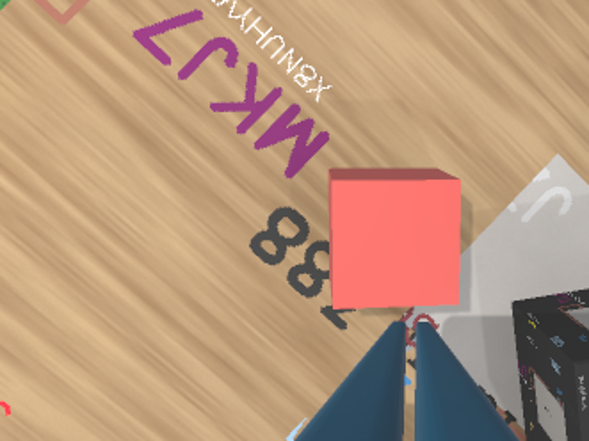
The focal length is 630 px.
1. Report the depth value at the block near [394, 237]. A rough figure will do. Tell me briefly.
Roughly 8 inches.
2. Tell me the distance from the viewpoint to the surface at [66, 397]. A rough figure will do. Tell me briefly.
Its depth is about 10 inches.
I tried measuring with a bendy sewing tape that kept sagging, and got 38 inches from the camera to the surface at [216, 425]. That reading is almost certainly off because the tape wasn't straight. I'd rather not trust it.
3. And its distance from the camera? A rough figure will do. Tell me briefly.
Looks like 10 inches.
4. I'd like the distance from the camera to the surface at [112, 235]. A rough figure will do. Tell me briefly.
Depth: 10 inches.
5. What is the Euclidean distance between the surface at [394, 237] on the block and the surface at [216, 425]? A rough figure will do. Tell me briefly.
Estimated: 4 inches.
